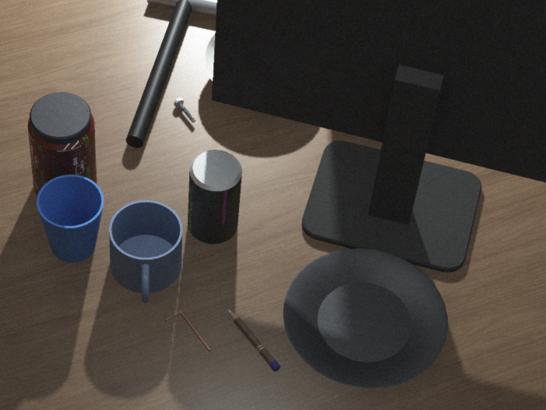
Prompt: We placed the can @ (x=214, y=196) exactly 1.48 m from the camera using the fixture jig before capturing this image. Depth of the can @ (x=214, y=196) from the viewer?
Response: 1.48 m

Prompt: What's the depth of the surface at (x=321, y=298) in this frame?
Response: around 1.51 m

